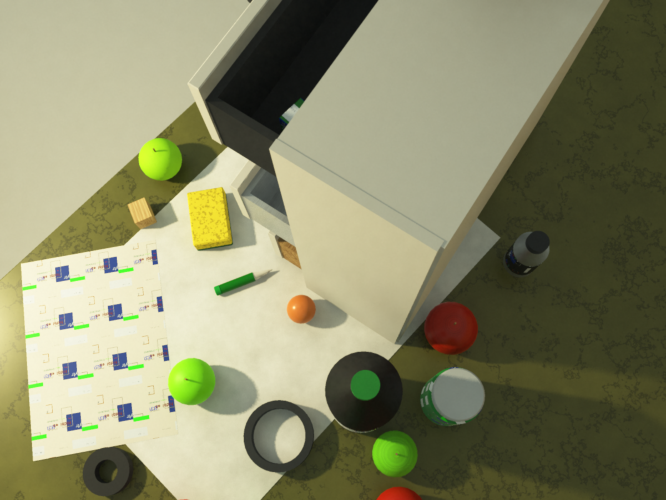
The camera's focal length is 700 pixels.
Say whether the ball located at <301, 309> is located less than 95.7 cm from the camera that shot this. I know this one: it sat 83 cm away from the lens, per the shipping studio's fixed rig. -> Yes.
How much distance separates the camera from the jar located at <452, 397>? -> The camera sees the jar located at <452, 397> at a depth of 72.6 cm.
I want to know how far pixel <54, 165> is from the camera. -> Along the camera's viewing axis, pixel <54, 165> is 171 cm out.
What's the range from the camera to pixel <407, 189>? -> The distance between the lens and pixel <407, 189> is 45.1 cm.
